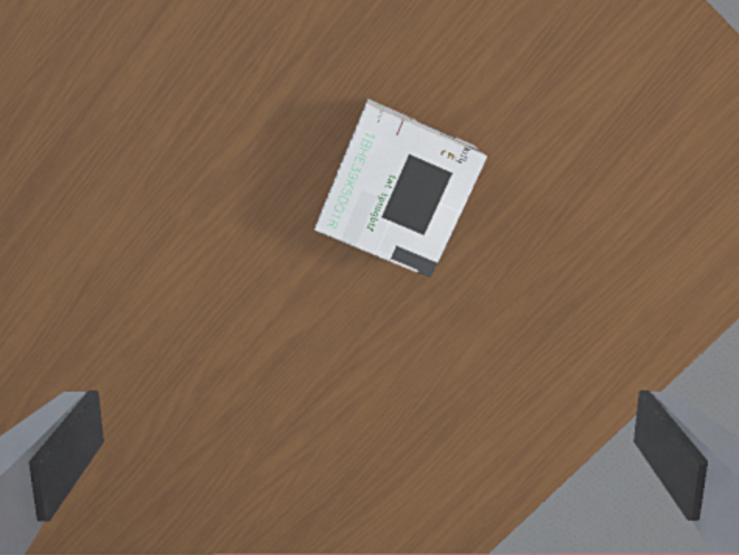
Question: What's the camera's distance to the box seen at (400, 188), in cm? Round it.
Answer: 39 centimeters.

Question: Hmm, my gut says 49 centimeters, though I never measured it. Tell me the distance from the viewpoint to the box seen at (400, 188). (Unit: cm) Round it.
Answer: 39 centimeters.

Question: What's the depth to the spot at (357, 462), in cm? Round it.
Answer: 50 centimeters.

